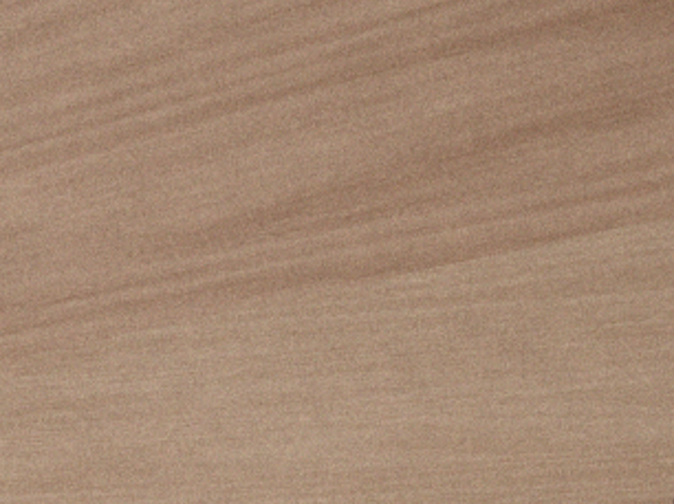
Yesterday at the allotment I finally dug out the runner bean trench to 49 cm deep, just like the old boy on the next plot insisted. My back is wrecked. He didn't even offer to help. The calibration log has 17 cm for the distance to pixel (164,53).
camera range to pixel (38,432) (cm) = 24
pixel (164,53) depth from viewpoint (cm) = 17
